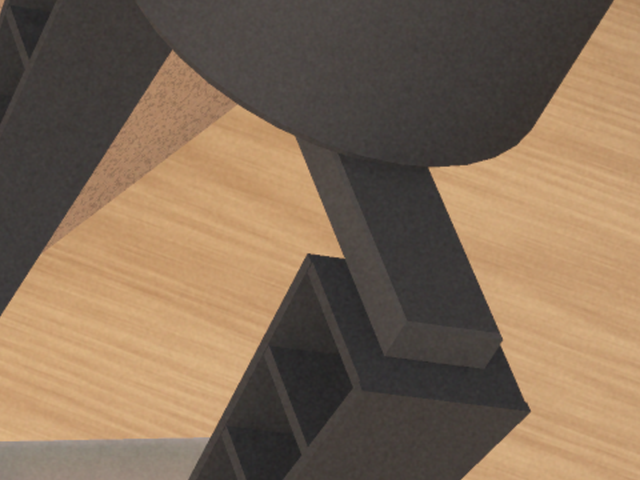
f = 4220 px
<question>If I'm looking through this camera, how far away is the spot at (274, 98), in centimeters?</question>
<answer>Approximately 50.5 cm.</answer>
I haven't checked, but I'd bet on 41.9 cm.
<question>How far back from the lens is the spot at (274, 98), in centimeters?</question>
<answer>Close to 50.5 cm.</answer>
